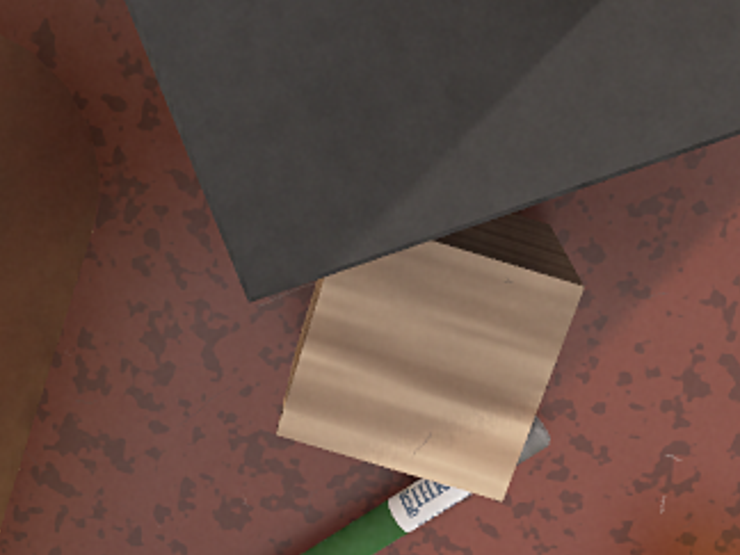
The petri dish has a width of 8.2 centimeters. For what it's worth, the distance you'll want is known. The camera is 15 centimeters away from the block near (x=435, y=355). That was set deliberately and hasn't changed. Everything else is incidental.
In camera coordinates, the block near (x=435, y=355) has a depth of 15 centimeters.
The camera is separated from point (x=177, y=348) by 18.6 centimeters.
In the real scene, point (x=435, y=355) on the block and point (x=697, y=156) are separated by 5.7 centimeters, point to point.
